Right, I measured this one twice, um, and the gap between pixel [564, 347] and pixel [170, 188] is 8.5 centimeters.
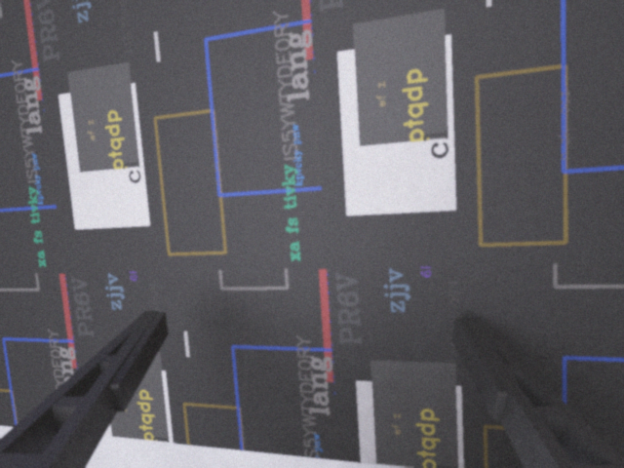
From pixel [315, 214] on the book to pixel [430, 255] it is 2.4 centimeters.
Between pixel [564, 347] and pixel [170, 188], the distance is 8.5 centimeters.
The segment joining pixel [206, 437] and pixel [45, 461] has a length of 5.6 centimeters.
